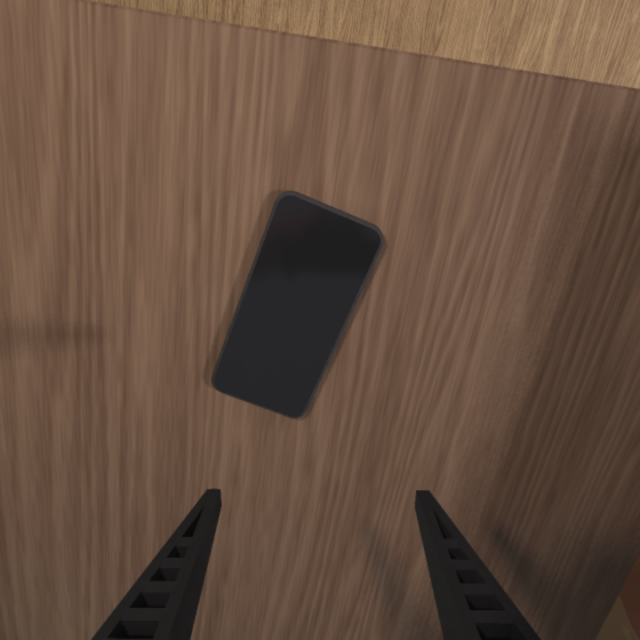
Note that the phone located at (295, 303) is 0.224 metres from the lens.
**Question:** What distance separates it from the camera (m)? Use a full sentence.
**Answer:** Seen from the camera, the phone located at (295, 303) lies at a depth of 0.224 metres.

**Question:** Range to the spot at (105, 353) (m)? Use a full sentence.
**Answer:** Measured from the camera, the spot at (105, 353) is 0.243 metres away.

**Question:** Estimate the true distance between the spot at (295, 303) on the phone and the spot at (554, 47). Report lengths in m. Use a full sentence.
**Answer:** Between the spot at (295, 303) on the phone and the spot at (554, 47), the distance is 0.726 metres.

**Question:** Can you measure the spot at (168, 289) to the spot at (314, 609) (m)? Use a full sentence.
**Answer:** In the real scene, the spot at (168, 289) and the spot at (314, 609) are separated by 0.229 metres, point to point.

